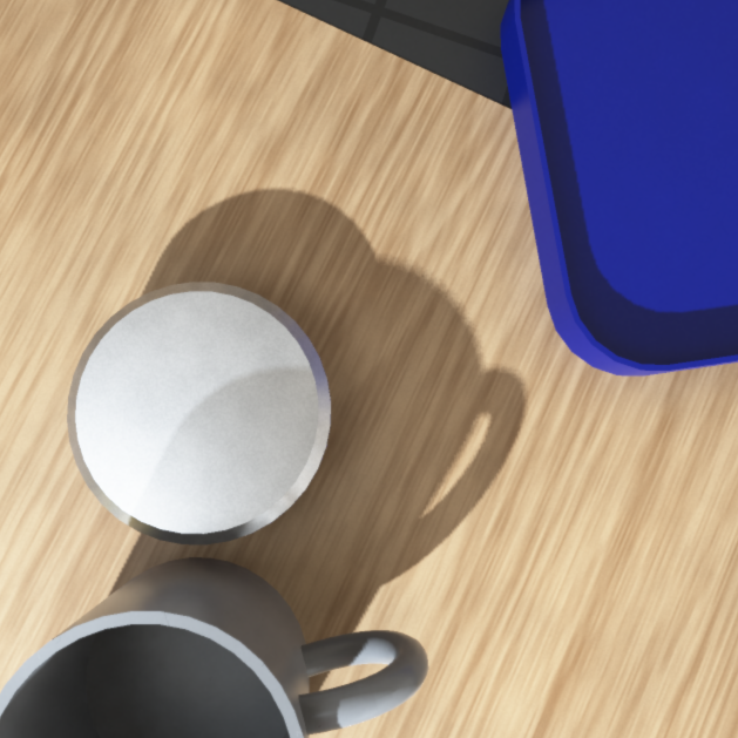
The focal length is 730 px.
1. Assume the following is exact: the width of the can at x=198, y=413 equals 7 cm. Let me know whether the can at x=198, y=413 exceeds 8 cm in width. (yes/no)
No.
